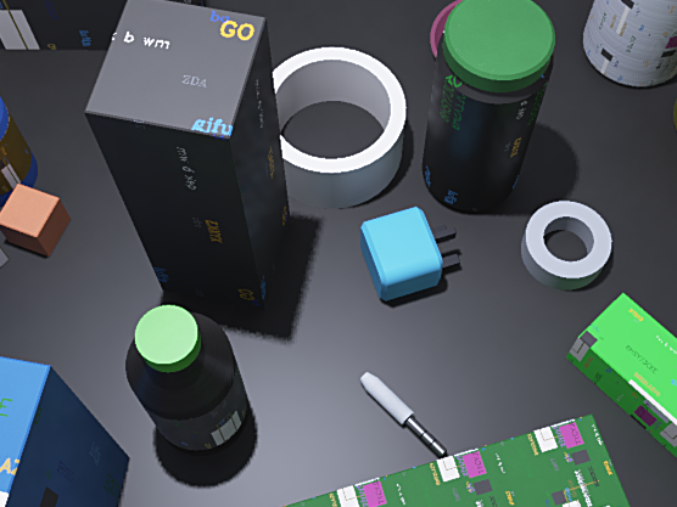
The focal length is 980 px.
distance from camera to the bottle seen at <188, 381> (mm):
487
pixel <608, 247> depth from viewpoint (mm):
615
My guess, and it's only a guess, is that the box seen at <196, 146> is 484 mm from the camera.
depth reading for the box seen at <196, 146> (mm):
446
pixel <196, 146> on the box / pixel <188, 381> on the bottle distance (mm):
120
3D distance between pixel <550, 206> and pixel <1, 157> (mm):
347
